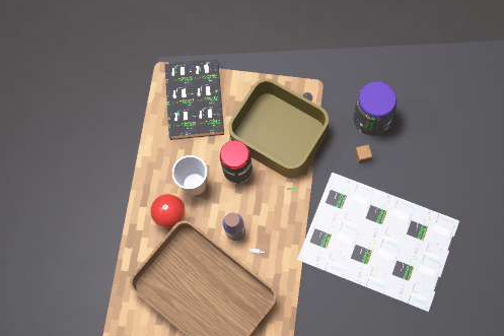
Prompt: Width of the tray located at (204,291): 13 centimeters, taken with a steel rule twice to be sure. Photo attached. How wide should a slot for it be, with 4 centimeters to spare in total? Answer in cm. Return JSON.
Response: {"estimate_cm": 17}

